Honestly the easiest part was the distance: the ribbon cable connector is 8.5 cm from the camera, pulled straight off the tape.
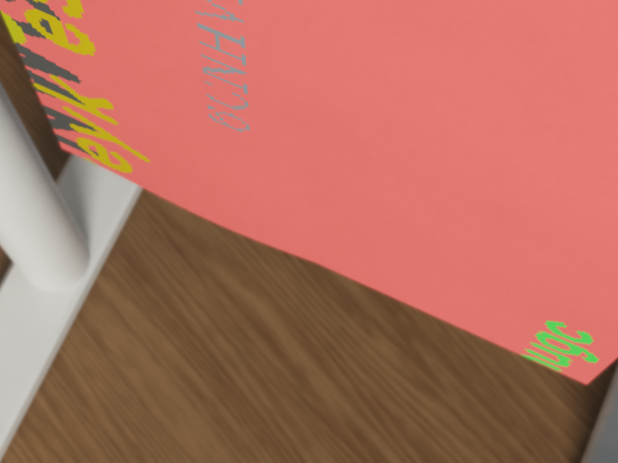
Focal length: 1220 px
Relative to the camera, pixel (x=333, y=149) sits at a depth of 18.7 cm.
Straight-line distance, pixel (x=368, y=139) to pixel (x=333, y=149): 1 cm.
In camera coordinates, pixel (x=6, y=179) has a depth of 35.1 cm.
